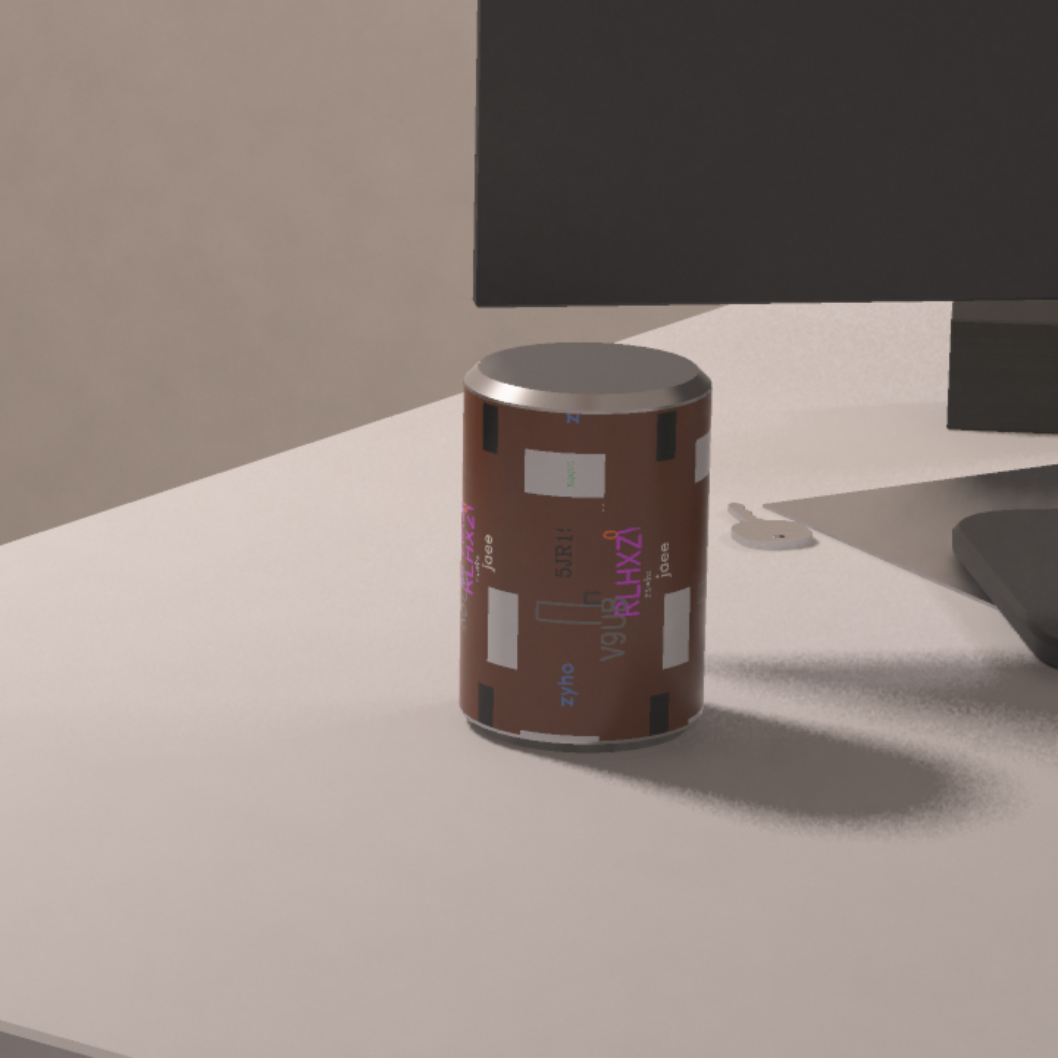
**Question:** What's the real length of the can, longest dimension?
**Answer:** 13 centimetres.

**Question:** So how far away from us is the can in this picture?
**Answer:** 152 centimetres.

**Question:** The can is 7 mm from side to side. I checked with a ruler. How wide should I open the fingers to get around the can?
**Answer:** Roughly 7 centimetres. The 7 mm figure must have the wrong number or unit.

